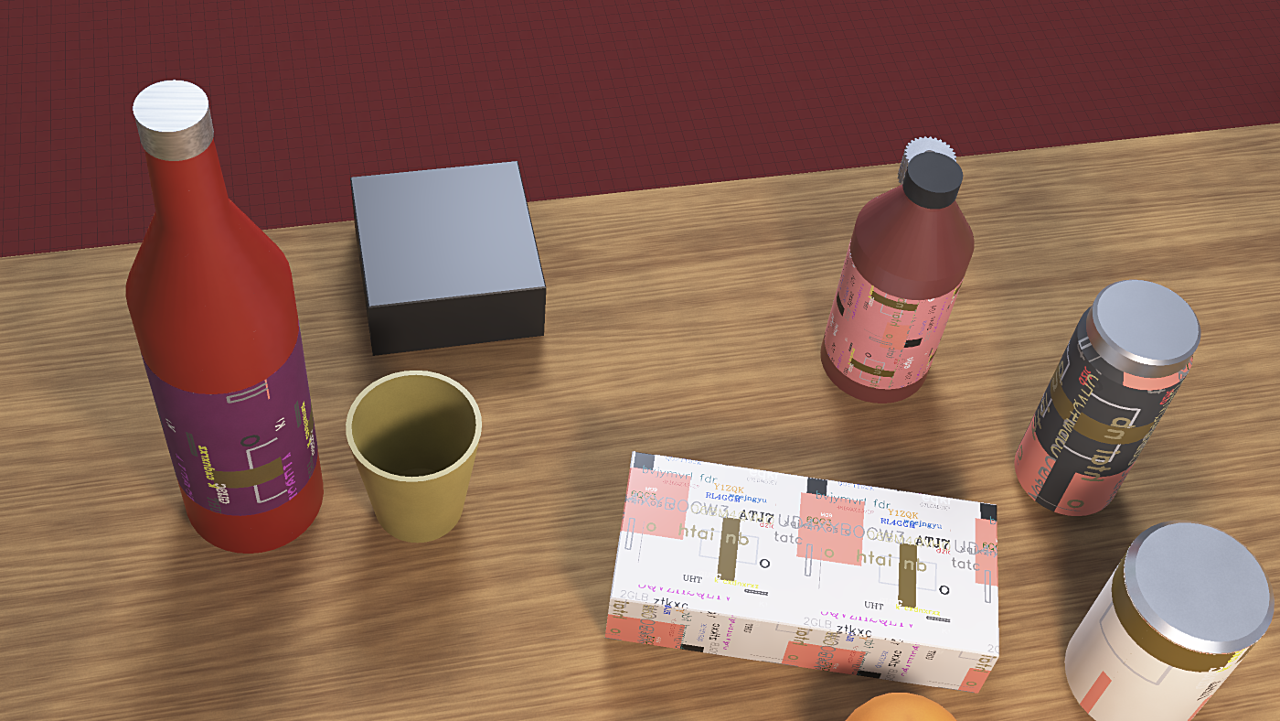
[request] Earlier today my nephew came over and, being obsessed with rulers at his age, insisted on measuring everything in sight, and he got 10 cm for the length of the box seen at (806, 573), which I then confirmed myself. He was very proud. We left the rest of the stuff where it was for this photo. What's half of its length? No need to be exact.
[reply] 5 cm
